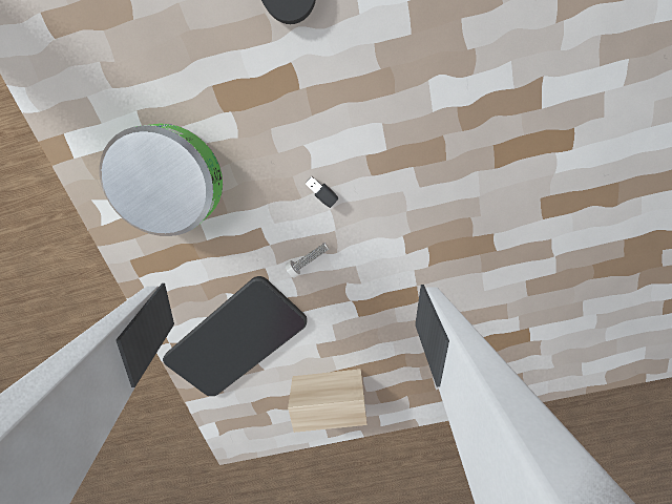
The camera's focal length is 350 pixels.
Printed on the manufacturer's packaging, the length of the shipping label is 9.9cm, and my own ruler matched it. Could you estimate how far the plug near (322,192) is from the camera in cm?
Roughly 29.4 cm
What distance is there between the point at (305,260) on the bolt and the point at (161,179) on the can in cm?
Roughly 13.2 cm
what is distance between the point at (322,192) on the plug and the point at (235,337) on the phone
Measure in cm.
Roughly 17.2 cm
